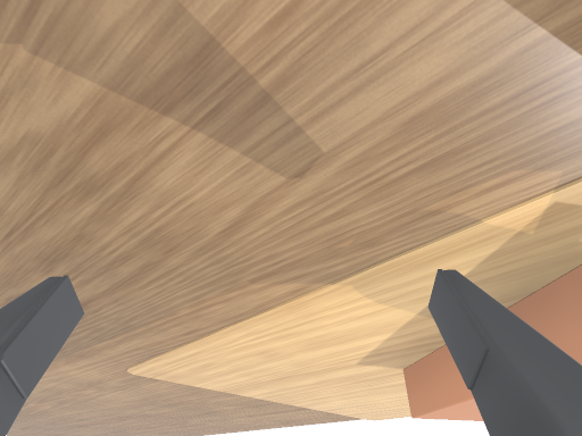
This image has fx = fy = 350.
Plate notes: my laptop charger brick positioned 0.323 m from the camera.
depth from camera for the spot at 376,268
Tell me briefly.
Around 0.157 m.
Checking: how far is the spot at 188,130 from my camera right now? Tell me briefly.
Approximately 0.098 m.
